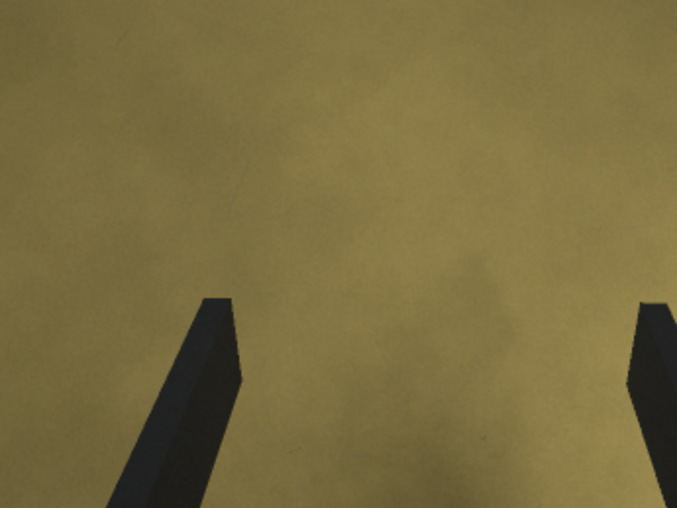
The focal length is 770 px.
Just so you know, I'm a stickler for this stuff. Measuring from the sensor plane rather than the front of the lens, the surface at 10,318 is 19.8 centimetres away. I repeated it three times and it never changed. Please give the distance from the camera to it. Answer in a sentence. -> The answer is 19.8 centimetres.
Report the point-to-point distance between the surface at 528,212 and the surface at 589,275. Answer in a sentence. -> I get 2.1 centimetres.
